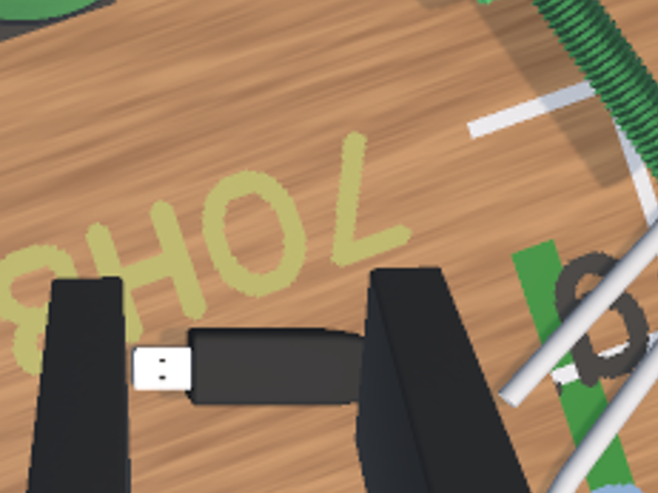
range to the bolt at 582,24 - 27.8 cm.
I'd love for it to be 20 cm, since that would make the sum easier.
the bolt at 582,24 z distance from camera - 27.8 cm.
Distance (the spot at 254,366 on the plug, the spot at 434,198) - 5.5 cm.
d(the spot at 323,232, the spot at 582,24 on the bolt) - 6.9 cm.
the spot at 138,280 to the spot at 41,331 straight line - 2.3 cm.
